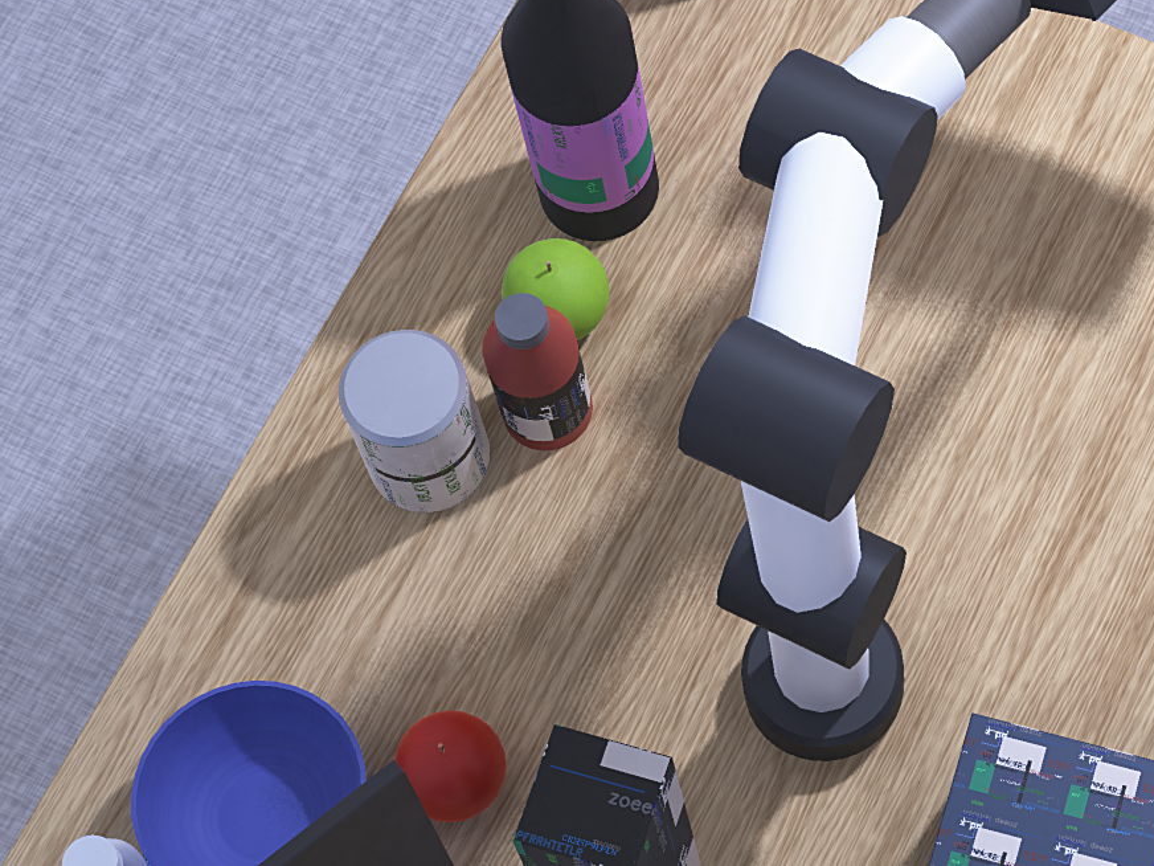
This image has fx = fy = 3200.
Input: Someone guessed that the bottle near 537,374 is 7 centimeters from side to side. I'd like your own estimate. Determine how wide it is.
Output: The bottle near 537,374 measures 5 centimeters across.
